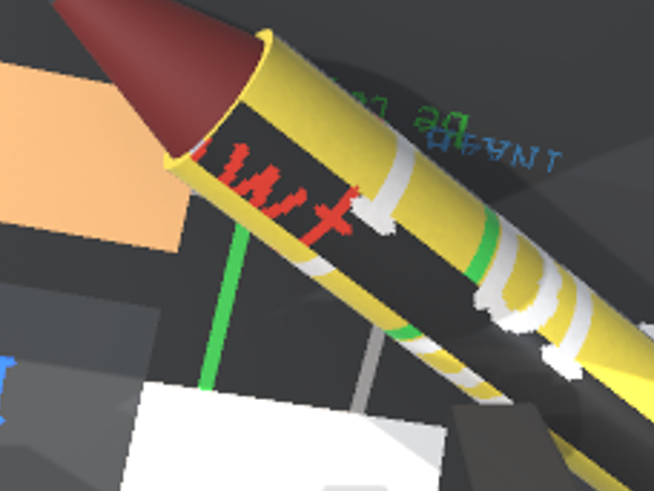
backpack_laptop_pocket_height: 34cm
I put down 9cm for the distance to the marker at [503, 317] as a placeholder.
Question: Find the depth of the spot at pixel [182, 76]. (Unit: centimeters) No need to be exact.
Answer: 10cm

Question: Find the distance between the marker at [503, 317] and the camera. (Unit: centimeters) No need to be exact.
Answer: 11cm

